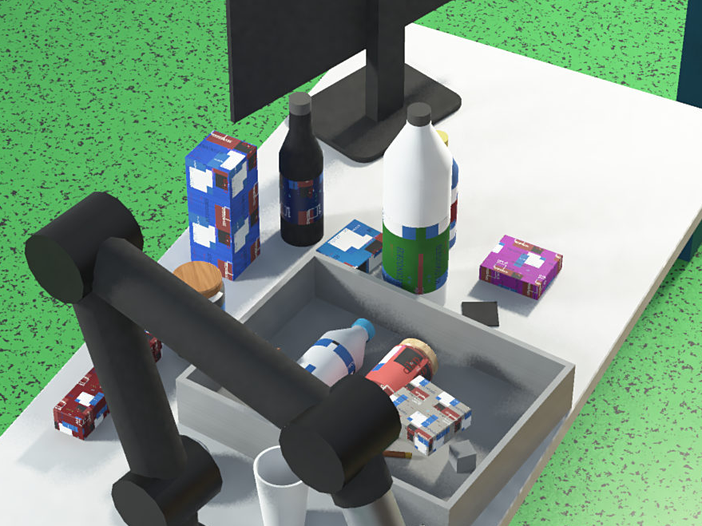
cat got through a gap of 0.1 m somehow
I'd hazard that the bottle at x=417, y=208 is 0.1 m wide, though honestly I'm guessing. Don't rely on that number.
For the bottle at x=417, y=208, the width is 0.09 m.
